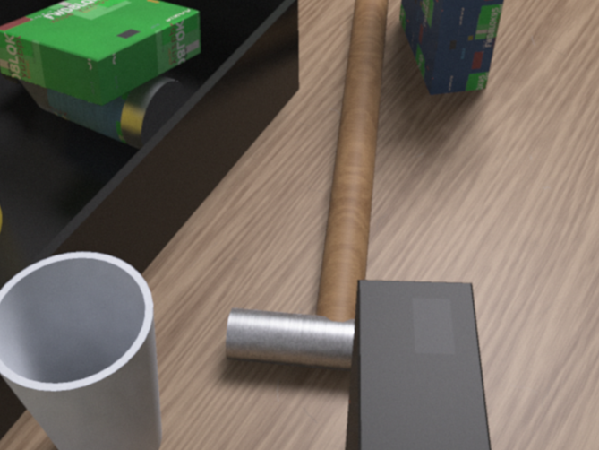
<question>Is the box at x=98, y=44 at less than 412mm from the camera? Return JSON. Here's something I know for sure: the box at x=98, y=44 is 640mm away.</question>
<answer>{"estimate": false}</answer>
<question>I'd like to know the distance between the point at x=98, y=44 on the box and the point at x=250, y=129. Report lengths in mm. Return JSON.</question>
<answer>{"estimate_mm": 152}</answer>
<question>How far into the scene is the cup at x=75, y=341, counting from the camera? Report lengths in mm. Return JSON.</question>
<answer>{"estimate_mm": 529}</answer>
